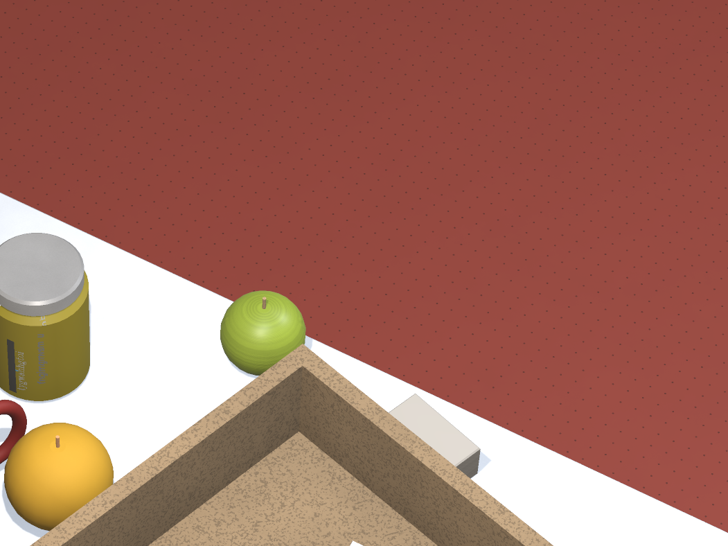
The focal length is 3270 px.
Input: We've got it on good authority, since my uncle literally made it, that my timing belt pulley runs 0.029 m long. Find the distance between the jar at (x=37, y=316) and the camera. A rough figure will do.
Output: The depth is 2.2 m.
